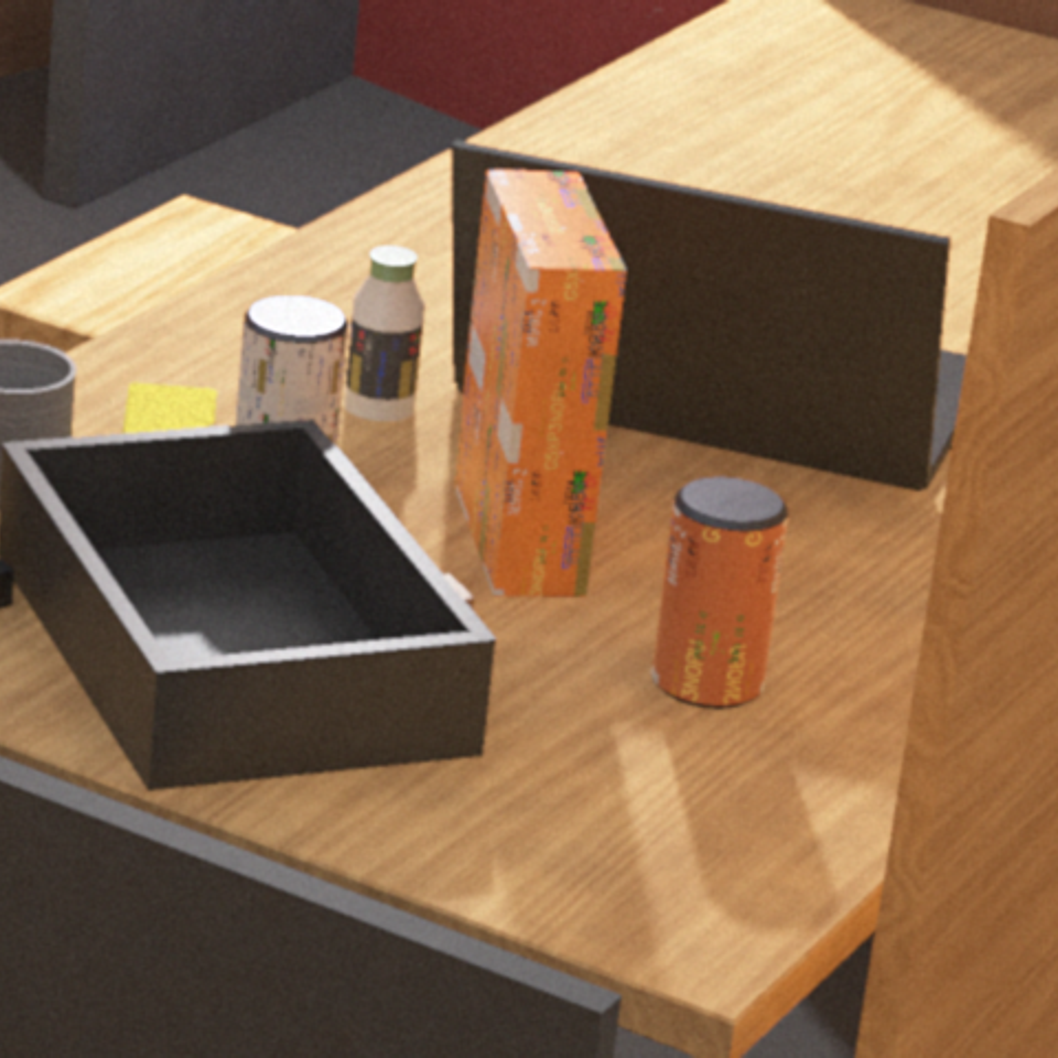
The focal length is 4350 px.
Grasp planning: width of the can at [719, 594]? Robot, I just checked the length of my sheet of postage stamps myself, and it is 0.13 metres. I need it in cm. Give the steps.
Distance ≈ 251.2 cm
Edges: (664, 585), (775, 601)
Span in pixels = √((775 − 664)² + (601 − 585)²) = 112 px
Real span = distance × span in pixels ÷ focal length = 251.2 × 112 ÷ 4350 = 6.5 cm
